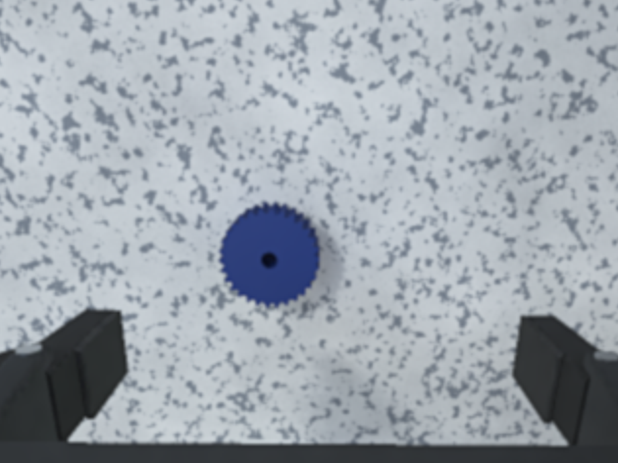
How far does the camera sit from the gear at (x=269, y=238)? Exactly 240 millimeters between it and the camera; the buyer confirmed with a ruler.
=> It's 240 millimeters away.
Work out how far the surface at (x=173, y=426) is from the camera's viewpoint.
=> The depth is 285 millimeters.
